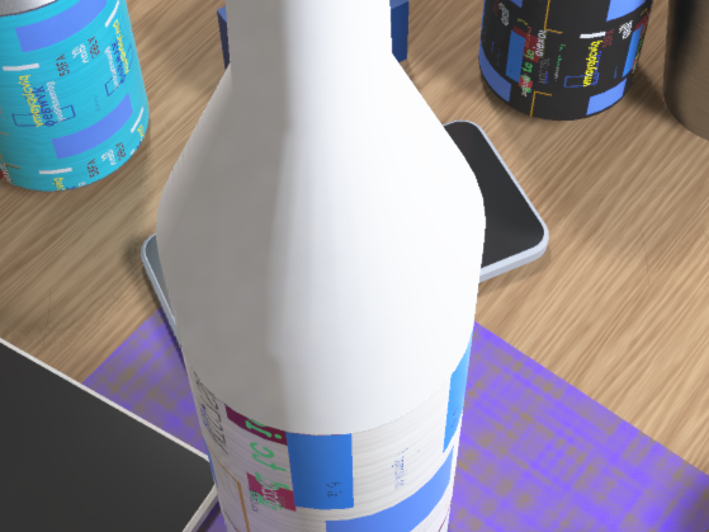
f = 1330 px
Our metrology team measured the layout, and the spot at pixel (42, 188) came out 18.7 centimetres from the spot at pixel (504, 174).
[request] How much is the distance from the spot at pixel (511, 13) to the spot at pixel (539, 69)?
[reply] I get 2.7 centimetres.
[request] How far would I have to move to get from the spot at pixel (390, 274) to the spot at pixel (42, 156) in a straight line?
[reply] I get 27.8 centimetres.
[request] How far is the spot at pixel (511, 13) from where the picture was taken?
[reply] The depth is 51.6 centimetres.
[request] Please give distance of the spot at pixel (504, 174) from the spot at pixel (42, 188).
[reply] 18.7 centimetres
